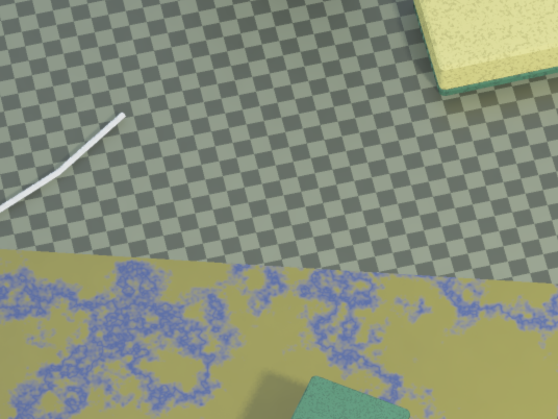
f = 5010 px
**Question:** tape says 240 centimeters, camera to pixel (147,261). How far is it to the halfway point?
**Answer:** 120 centimeters

